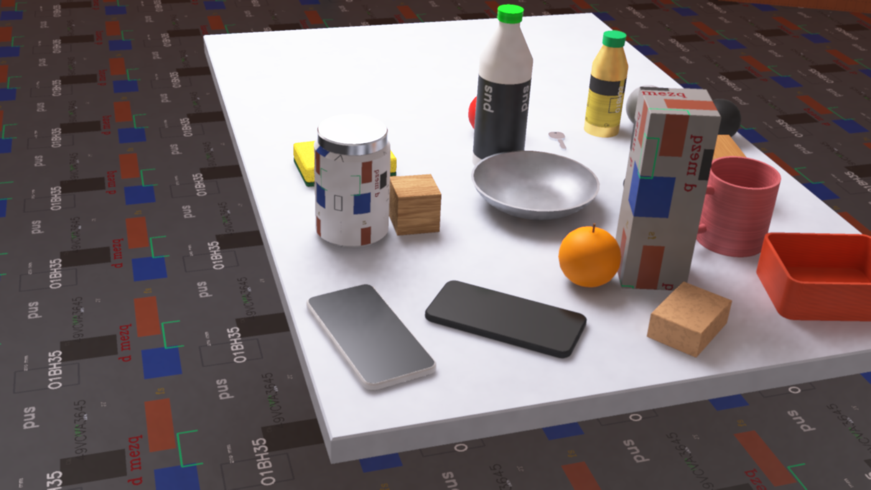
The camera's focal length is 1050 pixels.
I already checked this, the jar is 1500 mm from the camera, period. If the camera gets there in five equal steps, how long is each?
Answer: Going by the figure you gave, it's 300 mm.
